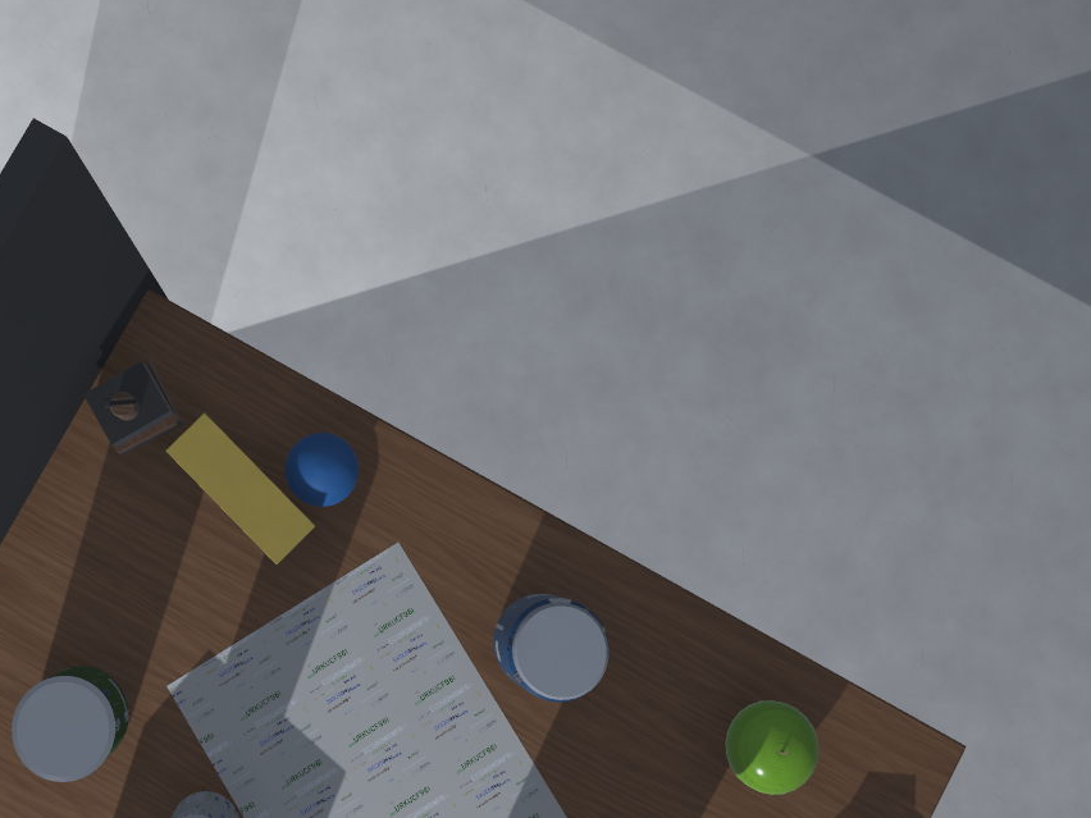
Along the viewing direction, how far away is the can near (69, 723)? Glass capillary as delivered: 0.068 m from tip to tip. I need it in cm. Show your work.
True size: about 9.1 cm
Endpoints: (26, 766), (113, 679)
Apparent size = sqrt((113 - 26)^2 + (766 - 679)^2) = 123 px
Focal length: about 1940 px
Distance = focal length * true size / apparent size = 1940 * 9.1 / 123 = 143.5 cm
